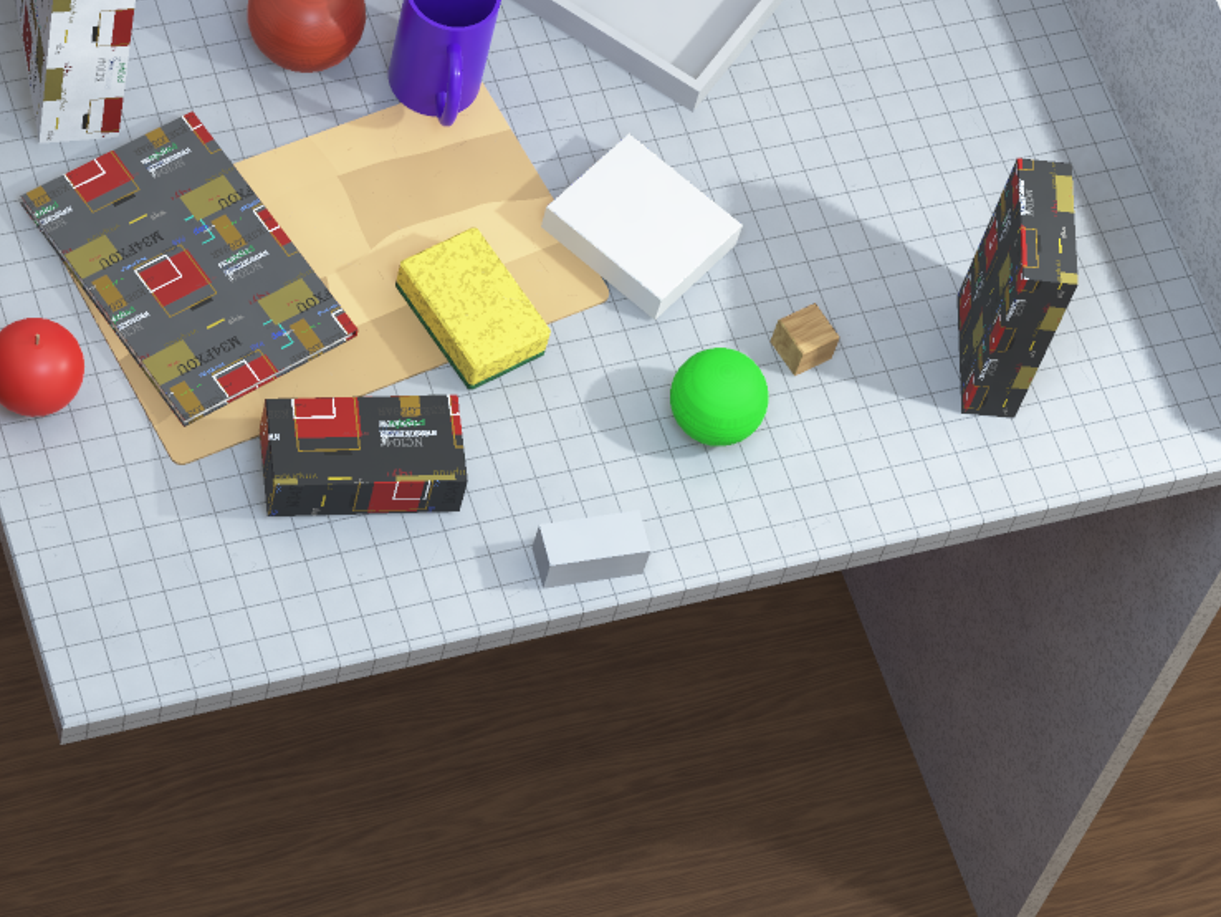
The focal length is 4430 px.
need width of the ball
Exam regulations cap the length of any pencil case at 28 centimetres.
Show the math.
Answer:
Distance ~ 296.9 cm
Edges: (670, 397), (766, 397)
Size in the image = 766 - 670 = 96 px
Physical size = distance * size in the image / focal length = 296.9 * 96 / 4430 = 6.4 cm
